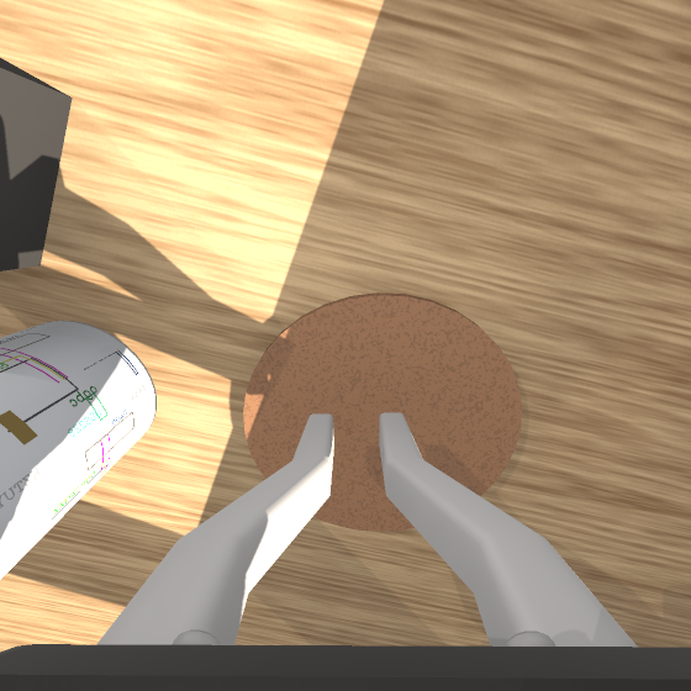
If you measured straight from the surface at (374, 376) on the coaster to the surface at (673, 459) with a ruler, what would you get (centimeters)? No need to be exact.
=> 12
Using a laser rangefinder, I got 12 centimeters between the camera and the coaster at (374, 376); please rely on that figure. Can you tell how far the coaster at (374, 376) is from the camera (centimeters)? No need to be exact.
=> 12
